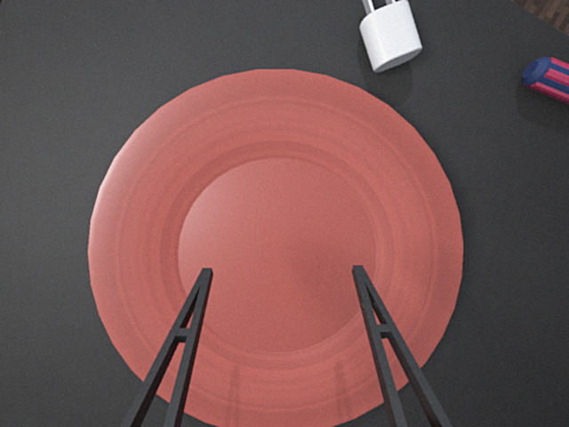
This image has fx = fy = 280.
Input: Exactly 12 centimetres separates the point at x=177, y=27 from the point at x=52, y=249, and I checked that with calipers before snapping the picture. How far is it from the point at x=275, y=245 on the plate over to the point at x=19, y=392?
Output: I get 15.2 centimetres.
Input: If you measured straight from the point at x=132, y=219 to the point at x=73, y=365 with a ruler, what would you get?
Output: Straight line: 8.6 centimetres.
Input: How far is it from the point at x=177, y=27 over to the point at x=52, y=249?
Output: I get 12 centimetres.
